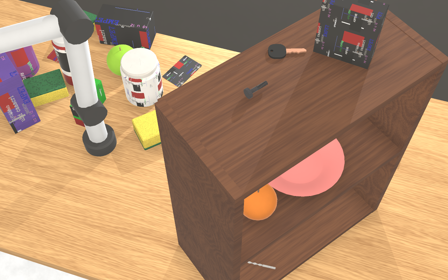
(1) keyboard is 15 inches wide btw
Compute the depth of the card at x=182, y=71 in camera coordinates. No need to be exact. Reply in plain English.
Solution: About 54 inches from the camera.
